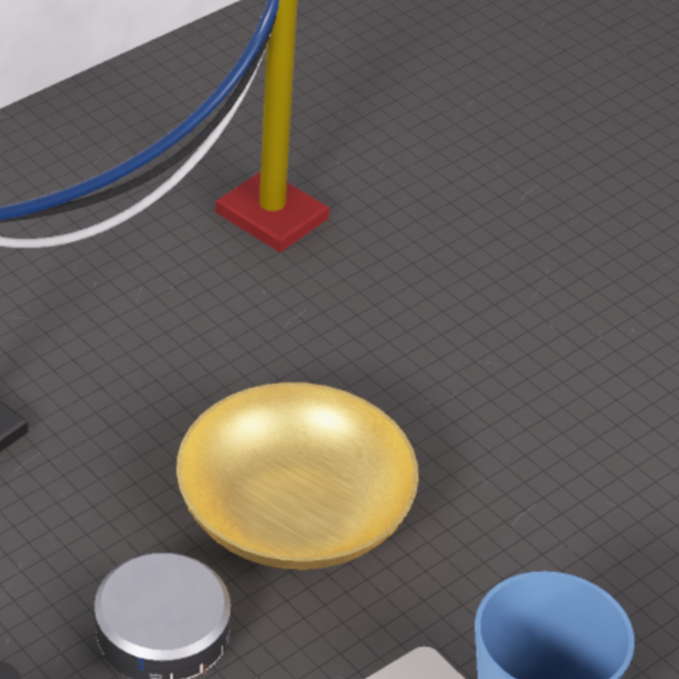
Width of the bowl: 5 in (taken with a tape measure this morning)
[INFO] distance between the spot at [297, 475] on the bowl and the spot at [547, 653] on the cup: 7 in
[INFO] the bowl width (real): 5 in
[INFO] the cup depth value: 37 in
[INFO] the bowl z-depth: 42 in
